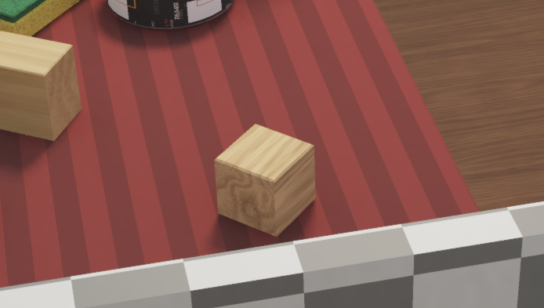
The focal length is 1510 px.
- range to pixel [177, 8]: 952 millimeters
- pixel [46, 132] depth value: 871 millimeters
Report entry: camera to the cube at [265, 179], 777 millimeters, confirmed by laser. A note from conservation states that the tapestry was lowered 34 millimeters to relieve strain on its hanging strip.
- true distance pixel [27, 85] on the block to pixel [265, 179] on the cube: 165 millimeters
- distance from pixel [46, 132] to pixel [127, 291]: 288 millimeters
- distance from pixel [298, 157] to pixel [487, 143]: 1199 millimeters
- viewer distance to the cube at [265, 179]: 777 millimeters
